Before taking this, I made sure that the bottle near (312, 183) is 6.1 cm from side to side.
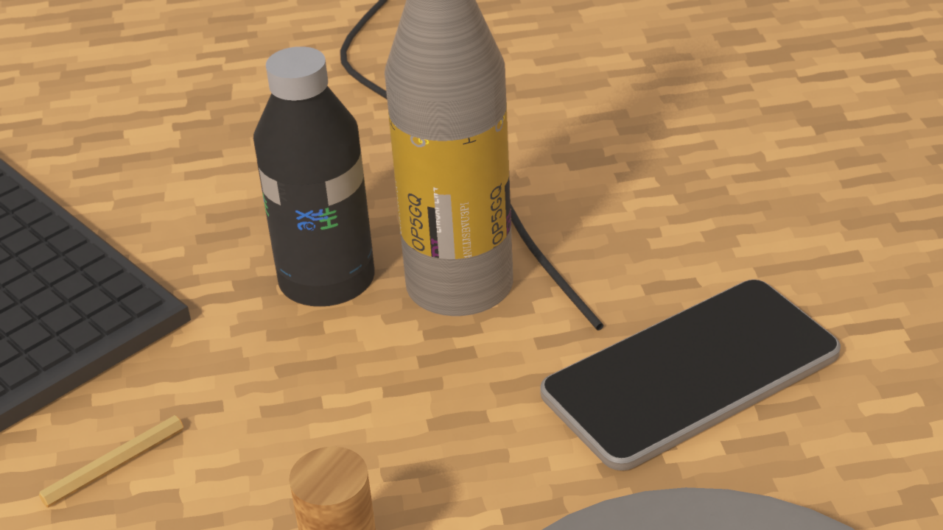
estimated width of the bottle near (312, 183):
6.1 cm
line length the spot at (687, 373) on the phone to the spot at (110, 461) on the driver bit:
33 cm
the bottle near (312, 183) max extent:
16.7 cm
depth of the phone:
84.2 cm
